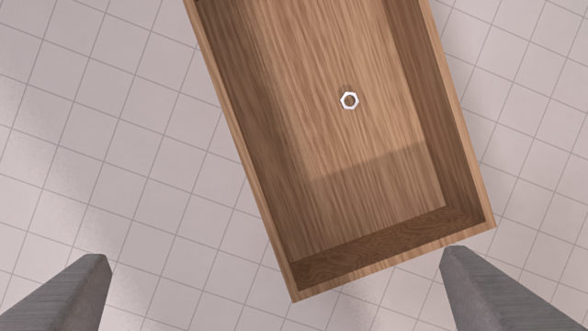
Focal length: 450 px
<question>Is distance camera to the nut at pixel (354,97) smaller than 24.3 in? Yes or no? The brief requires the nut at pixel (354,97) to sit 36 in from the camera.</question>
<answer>Yes.</answer>
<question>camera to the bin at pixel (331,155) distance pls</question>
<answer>10.5 in.</answer>
